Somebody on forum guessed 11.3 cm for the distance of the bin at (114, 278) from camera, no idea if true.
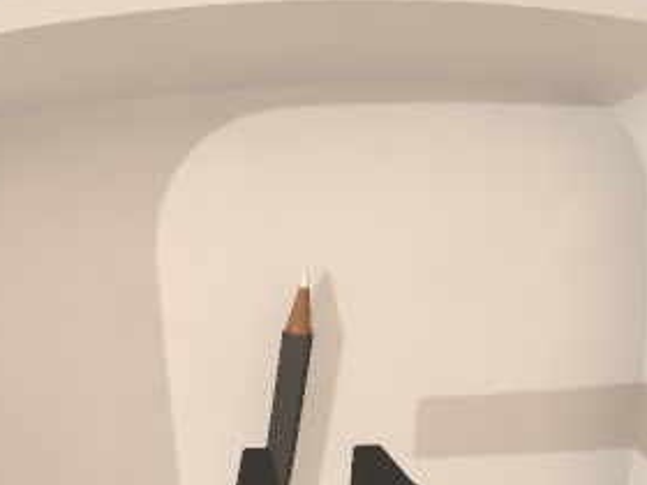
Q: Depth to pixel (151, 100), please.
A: 14.7 cm
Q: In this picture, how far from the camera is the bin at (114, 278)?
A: 14.9 cm
